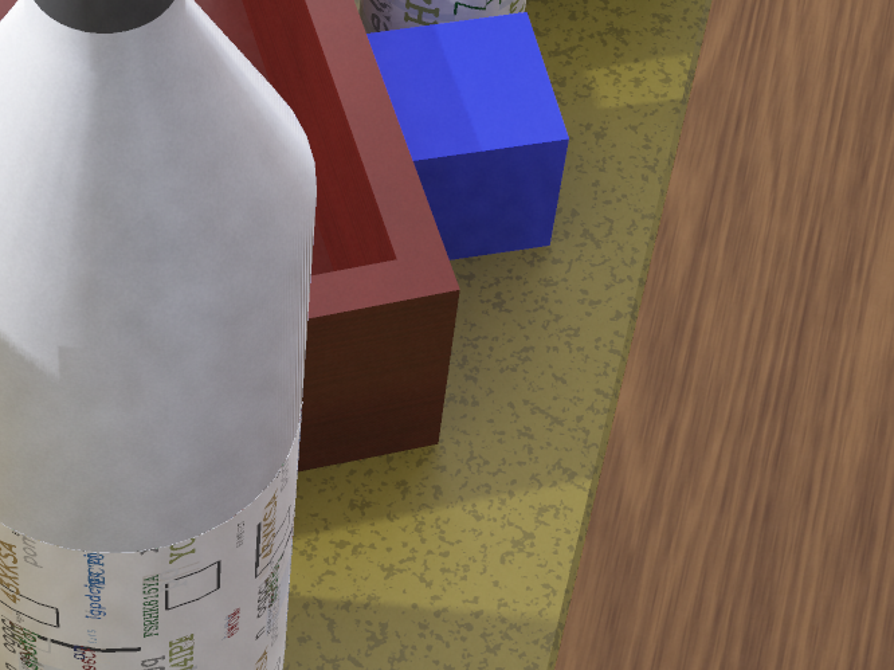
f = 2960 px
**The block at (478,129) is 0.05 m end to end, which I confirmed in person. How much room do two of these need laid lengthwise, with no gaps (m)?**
0.1 meters

